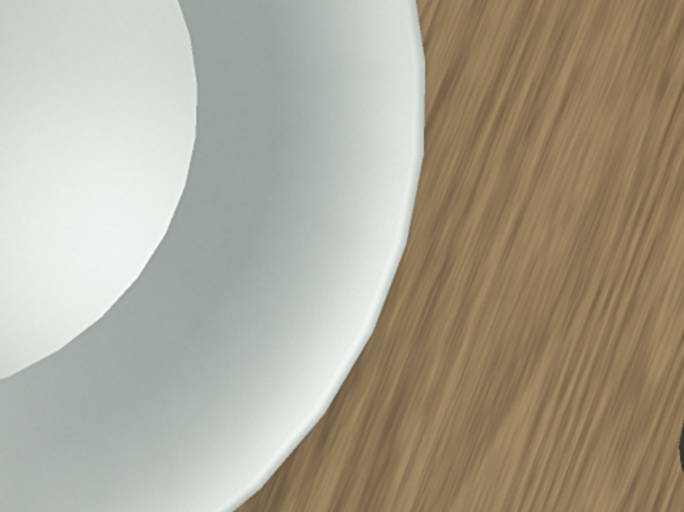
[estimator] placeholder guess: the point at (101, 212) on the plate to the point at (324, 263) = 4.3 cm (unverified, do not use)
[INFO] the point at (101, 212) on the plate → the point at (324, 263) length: 5.5 cm
